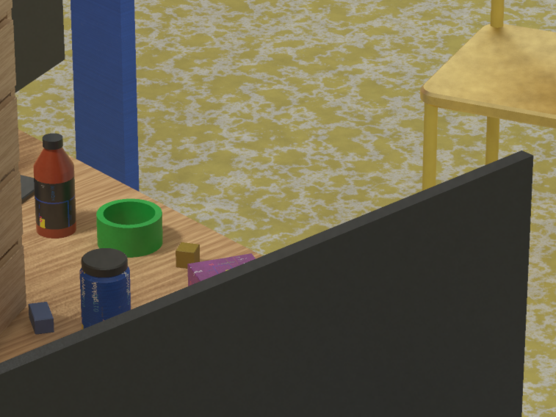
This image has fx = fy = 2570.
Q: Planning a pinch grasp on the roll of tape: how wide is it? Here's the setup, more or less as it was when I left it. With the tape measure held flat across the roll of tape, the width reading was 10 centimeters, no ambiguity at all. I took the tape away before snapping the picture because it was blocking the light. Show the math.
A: True span = 10.0 cm (from the question)
So the width is 10.0 cm.
